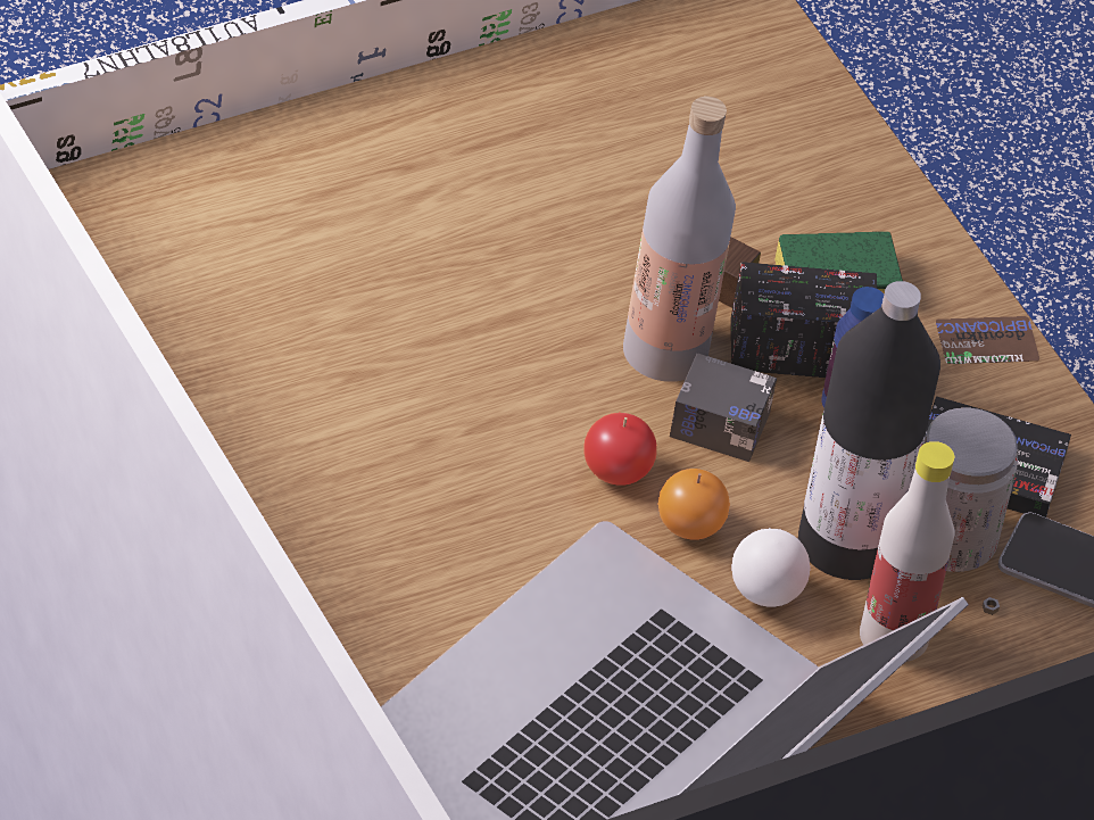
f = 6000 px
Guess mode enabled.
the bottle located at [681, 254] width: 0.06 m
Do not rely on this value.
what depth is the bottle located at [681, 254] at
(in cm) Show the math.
Actual span ≈ 7.4 cm
Edges: (643, 231), (728, 246)
Span in the image = √((728 − 643)² + (246 − 231)²) = 86 px
Distance = focal length × actual span / span in the image = 6000 × 7.4 / 86 = 516.3 cm
